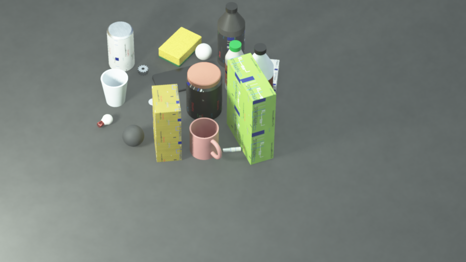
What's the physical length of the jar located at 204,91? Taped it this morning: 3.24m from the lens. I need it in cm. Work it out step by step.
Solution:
Distance from the camera ≈ 324.0 cm, as given
Edge pixels: (204, 62), (204, 117)
Apparent size = 117 − 62 = 55 px
Focal length ≈ 1560 px
Real size = distance from the camera × apparent size / focal length = 324.0 × 55 / 1560 = 11.4 cm
